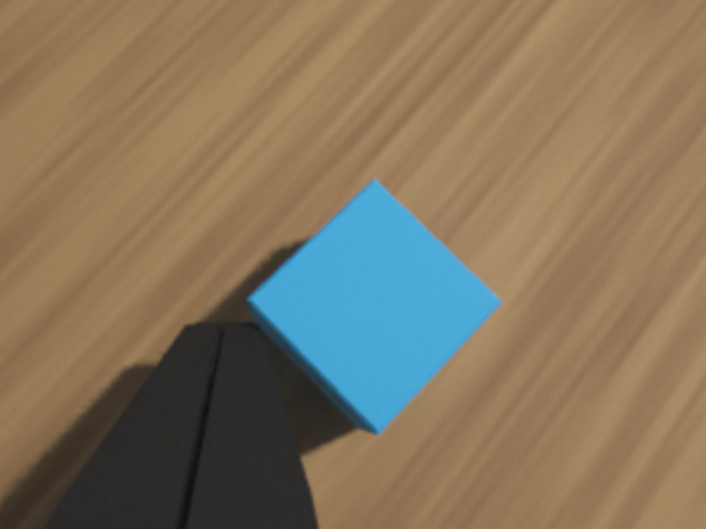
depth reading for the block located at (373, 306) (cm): 15.8
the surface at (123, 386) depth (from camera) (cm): 18.8
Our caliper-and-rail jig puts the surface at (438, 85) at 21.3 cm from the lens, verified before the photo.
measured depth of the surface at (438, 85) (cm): 21.3
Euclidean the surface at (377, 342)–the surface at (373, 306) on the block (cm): 0.8
